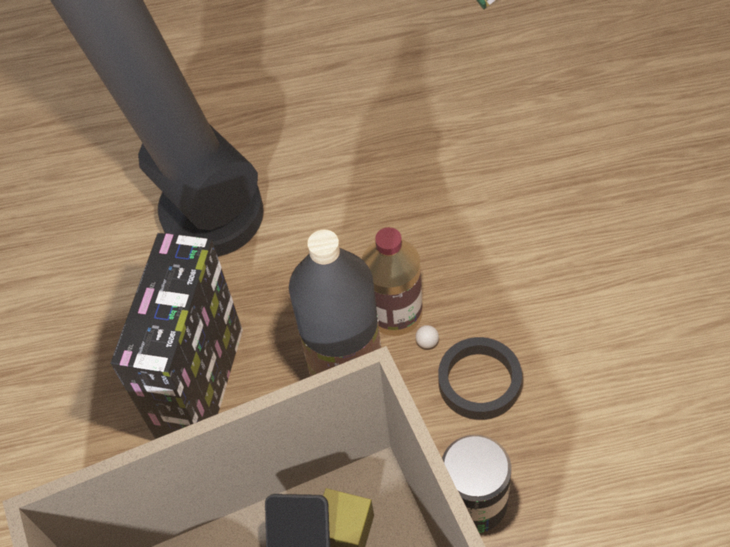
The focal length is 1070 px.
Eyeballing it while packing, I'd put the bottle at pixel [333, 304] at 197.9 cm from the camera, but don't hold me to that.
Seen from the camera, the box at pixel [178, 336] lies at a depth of 111.5 cm.
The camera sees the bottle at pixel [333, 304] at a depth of 107.3 cm.
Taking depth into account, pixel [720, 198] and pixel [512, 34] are 40 cm apart.
